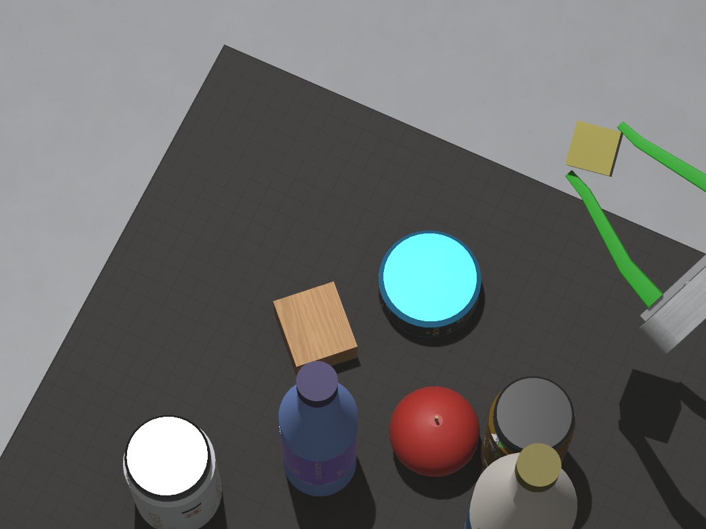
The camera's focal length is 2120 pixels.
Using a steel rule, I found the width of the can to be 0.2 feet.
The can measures 0.2 feet across.
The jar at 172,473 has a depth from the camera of 3.8 feet.
